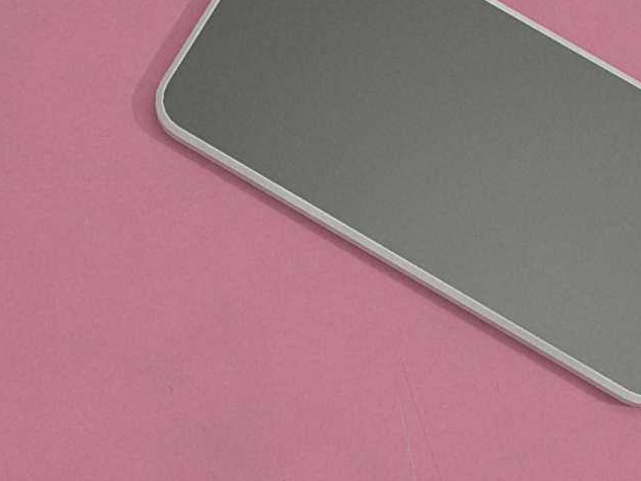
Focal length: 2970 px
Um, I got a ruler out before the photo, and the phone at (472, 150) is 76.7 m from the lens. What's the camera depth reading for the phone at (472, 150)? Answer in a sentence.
About 76.7 cm, going by the photo. Is 76.7 m a typo?
